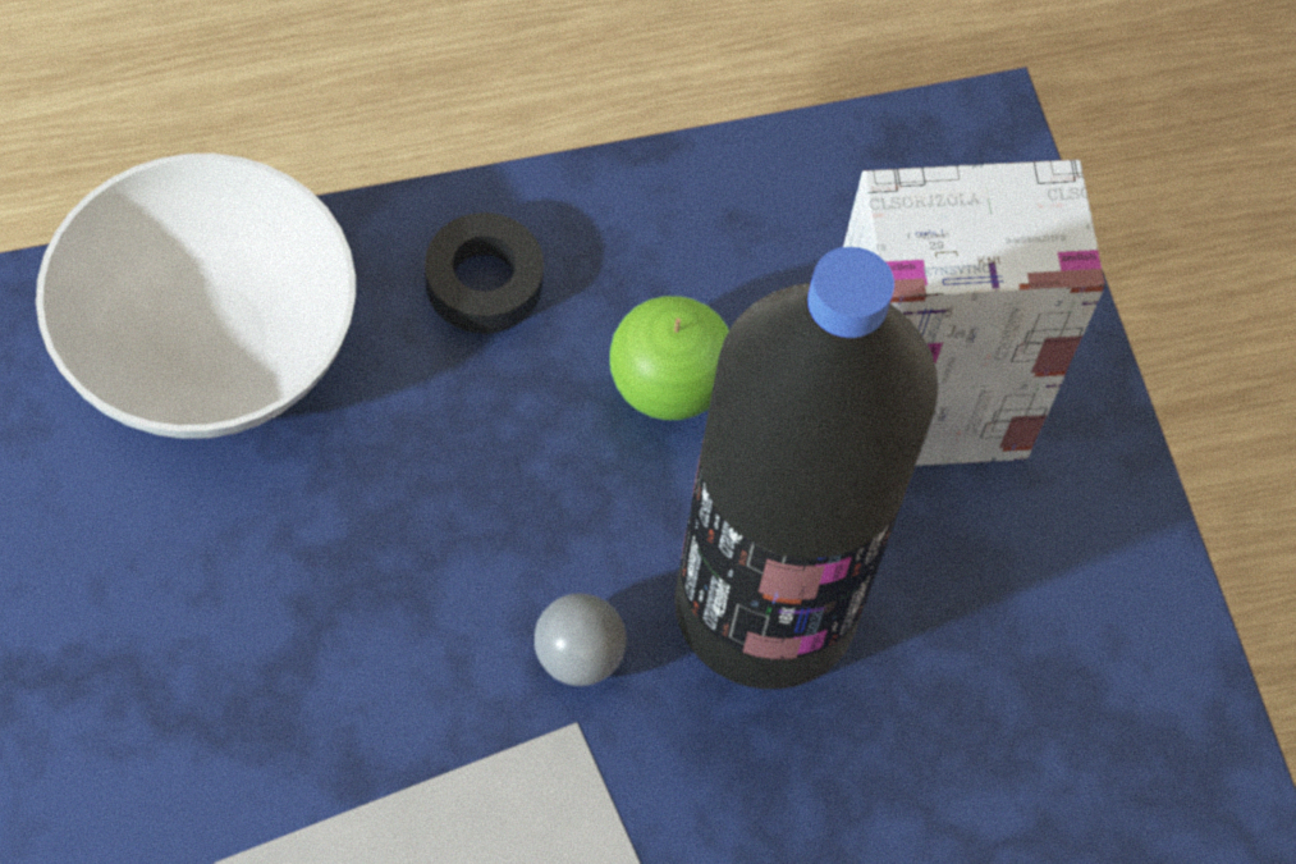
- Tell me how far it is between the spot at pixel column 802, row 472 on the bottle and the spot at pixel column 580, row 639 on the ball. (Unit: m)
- 0.208 m
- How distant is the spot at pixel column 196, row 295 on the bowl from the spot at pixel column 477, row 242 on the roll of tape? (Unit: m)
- 0.145 m
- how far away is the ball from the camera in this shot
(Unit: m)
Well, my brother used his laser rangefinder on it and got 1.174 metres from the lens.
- 1.174 m
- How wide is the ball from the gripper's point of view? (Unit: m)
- 0.041 m
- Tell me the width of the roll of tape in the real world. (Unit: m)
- 0.059 m
